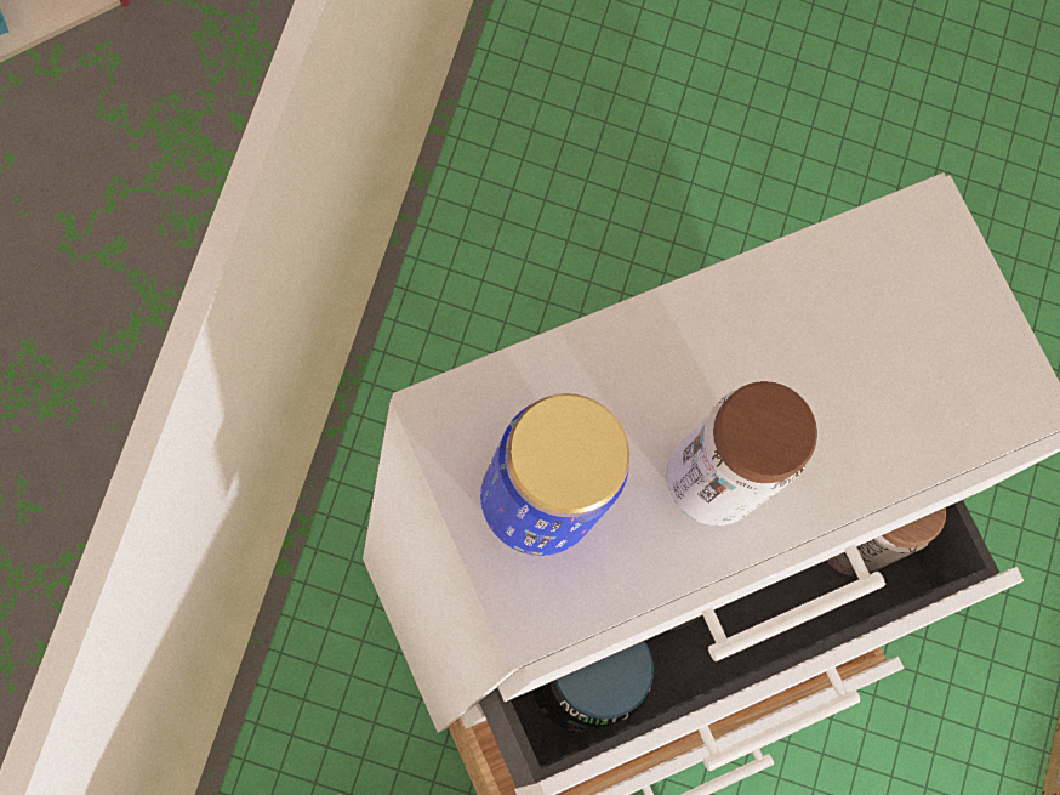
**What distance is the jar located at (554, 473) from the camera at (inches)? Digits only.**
35.8

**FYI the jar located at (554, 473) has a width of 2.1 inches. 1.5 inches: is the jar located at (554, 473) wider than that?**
yes

